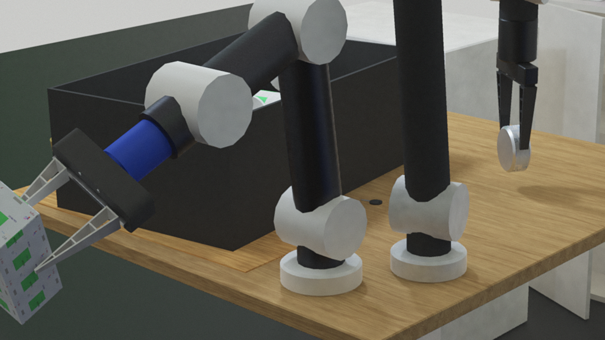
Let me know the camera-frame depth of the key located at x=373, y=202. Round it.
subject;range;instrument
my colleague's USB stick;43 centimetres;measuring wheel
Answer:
221 centimetres or so.
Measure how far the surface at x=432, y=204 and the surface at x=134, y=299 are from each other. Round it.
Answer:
Somewhere around 209 centimetres.
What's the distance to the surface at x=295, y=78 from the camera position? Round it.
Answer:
The surface at x=295, y=78 sits about 172 centimetres away.
